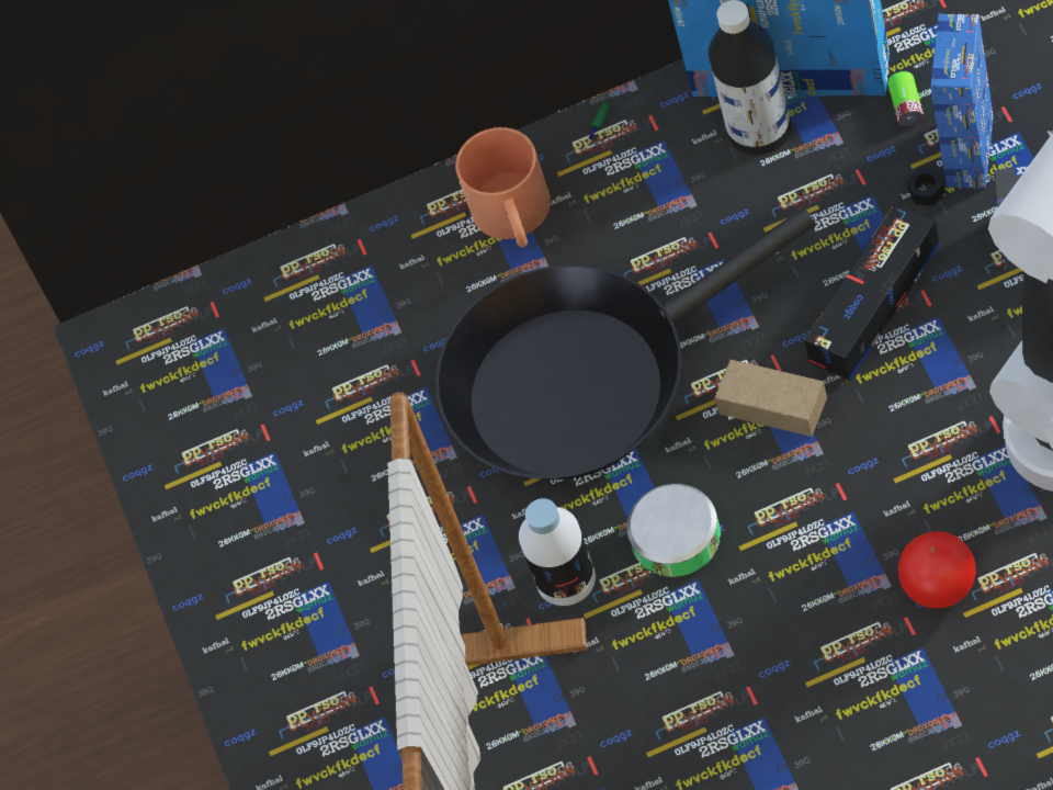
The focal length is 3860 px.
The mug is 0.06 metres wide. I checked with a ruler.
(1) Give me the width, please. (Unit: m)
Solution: 0.06 metres
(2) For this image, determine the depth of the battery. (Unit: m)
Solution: 2.96 metres
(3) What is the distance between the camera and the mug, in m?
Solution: 2.99 metres
